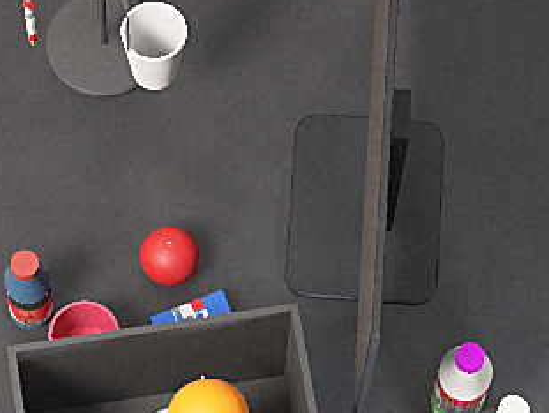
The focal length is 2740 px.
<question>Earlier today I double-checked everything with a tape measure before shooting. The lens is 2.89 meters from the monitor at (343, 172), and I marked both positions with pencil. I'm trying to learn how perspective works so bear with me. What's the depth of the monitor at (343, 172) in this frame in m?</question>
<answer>2.89 meters</answer>
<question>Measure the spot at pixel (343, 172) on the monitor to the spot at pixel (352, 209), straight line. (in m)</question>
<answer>0.04 meters</answer>
